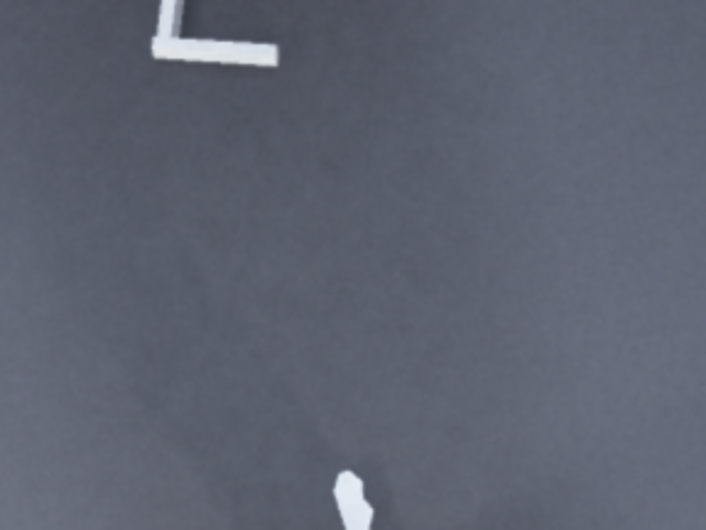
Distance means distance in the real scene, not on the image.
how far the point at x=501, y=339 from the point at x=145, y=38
around 10.5 cm

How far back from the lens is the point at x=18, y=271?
around 20.4 cm

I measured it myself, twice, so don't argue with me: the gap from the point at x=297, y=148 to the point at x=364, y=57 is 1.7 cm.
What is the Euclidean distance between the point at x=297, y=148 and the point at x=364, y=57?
1.7 cm

